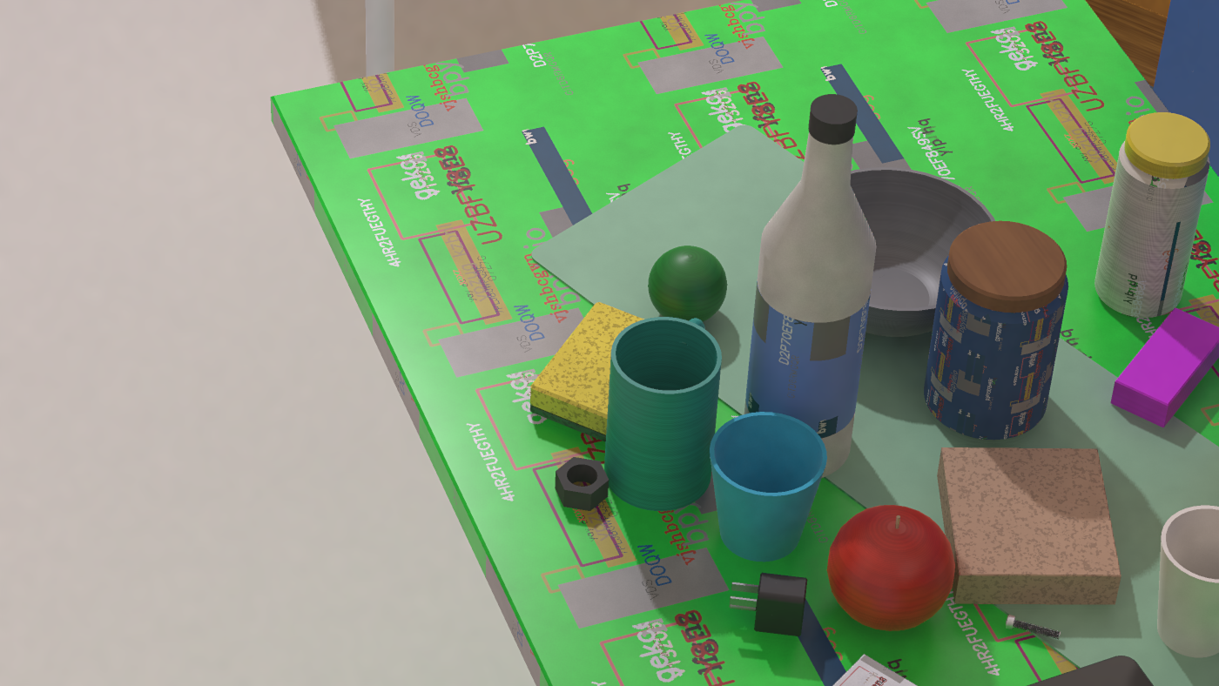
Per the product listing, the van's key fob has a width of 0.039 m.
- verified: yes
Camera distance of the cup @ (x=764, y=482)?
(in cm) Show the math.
Physical size ≈ 7.0 cm
Endpoints: (712, 467), (812, 503)
Size in the image = √((812 − 712)² + (503 − 467)²) = 106 px
Focal length ≈ 3410 px
Depth = focal length × physical size / size in the image = 3410 × 7.0 / 106 = 225.2 cm
